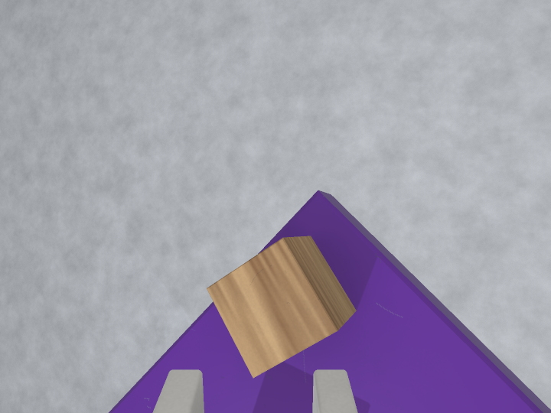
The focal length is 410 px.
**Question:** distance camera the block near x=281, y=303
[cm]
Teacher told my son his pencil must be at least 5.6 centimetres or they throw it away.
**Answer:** 15

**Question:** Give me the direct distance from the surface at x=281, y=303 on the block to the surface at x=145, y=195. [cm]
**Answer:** 98.3

